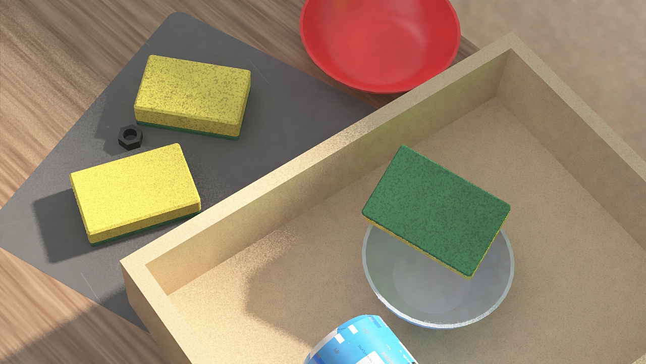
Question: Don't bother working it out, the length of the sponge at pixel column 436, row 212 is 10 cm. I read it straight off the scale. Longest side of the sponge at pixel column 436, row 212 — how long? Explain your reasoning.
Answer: True size = 10.0 cm (as stated)
So the length is 10.0 cm.
